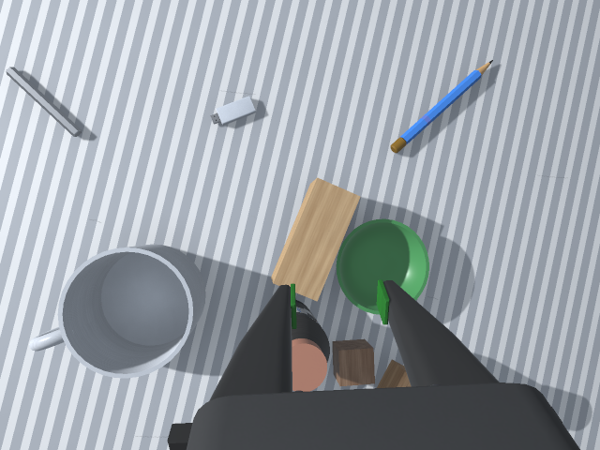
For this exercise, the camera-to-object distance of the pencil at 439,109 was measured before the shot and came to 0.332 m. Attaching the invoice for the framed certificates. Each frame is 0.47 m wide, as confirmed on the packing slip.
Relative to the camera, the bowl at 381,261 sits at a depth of 0.329 m.
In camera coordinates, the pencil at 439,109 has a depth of 0.332 m.
